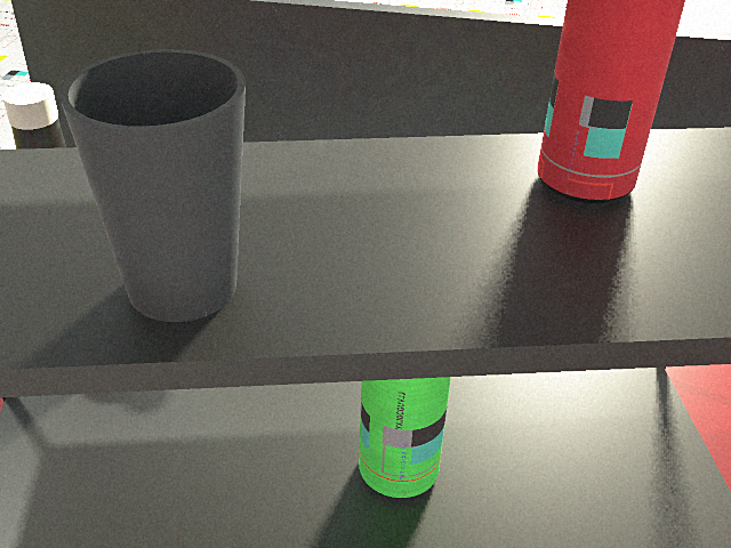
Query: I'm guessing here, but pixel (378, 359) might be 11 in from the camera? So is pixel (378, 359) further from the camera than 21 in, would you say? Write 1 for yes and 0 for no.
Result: 0
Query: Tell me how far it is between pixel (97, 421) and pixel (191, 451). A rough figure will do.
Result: Approximately 3 in.
